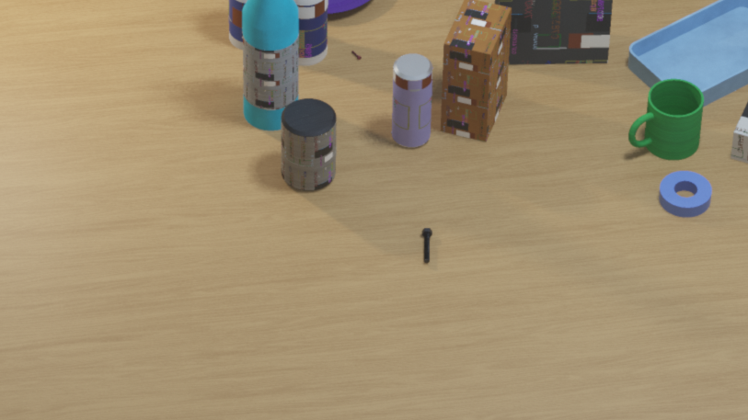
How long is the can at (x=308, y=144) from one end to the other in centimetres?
13 centimeters, roughly.
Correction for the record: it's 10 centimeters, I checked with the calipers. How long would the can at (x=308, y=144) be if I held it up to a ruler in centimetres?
It's 10 centimeters long.
